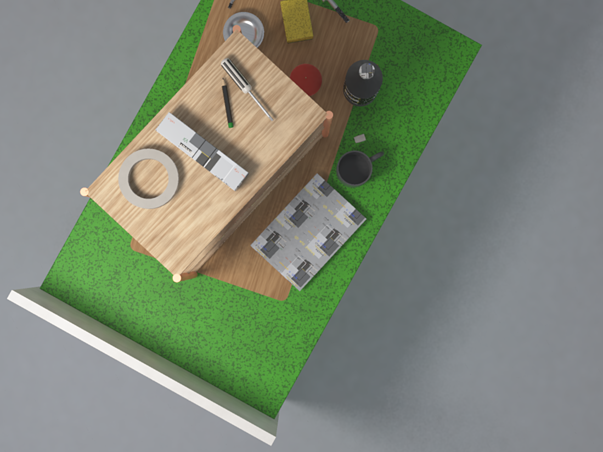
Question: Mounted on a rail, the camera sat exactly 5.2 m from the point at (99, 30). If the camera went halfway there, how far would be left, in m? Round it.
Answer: 2.6 m

